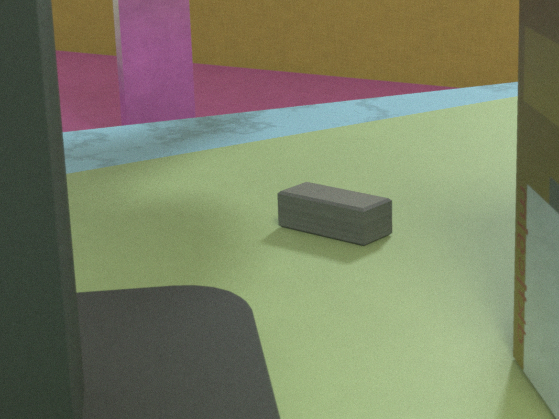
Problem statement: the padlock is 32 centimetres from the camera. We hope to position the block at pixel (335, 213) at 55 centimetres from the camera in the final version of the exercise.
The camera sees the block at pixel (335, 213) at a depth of 54 centimetres.
